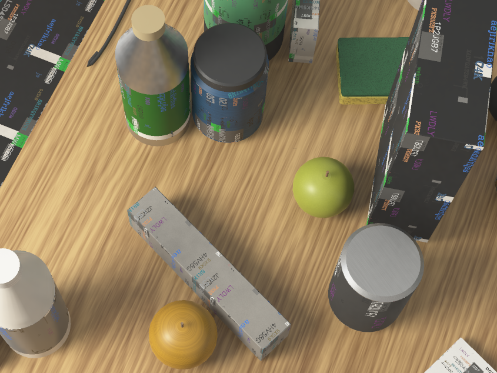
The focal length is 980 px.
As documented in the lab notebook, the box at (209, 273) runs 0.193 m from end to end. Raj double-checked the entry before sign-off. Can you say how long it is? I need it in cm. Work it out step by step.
Actual size = 19.3 cm (as stated)
So the length is 19.3 cm.
